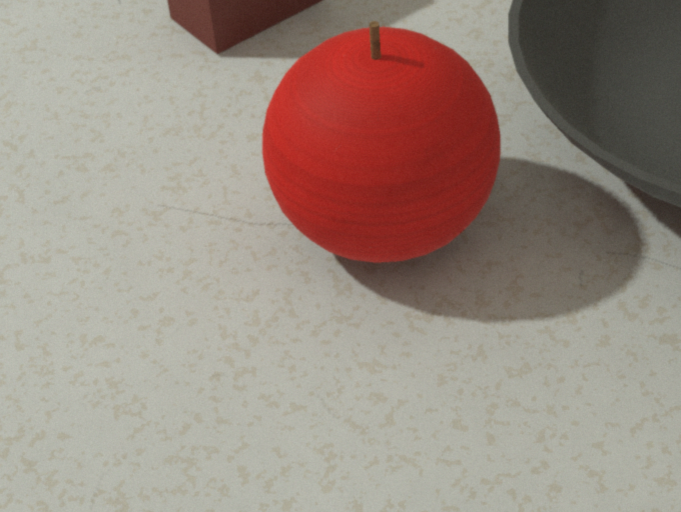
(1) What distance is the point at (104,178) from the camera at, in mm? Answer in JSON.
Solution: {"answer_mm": 419}
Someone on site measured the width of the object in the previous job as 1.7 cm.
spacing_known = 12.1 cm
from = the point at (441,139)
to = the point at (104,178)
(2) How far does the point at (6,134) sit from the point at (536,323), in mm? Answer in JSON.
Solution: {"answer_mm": 181}
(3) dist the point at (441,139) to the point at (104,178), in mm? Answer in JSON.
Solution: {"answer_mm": 121}
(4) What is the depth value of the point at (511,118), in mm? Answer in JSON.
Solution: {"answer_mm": 435}
